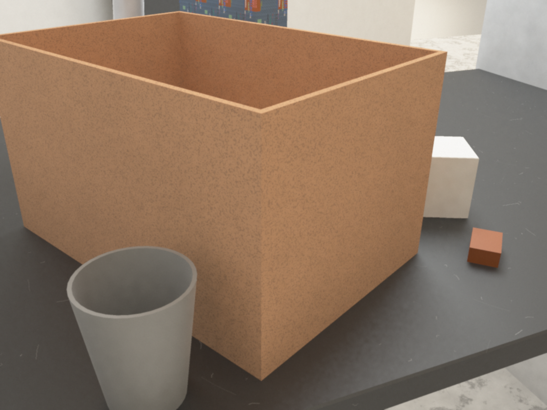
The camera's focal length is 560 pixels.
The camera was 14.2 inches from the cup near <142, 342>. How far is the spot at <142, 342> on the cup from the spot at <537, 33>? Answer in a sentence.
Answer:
Measured in 3D, the distance from the spot at <142, 342> on the cup to the spot at <537, 33> is 47.6 inches.
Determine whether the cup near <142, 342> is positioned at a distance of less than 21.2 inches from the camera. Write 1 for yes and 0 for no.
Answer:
1
